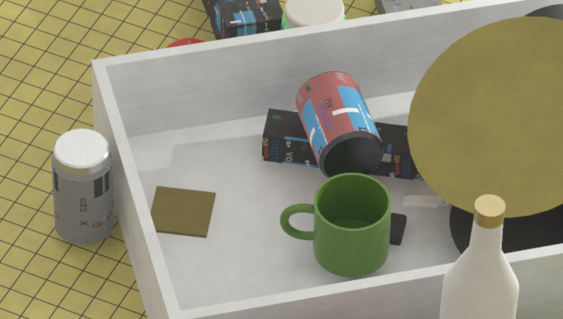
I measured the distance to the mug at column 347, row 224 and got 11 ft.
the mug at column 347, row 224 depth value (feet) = 11
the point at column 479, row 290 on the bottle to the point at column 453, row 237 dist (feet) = 1
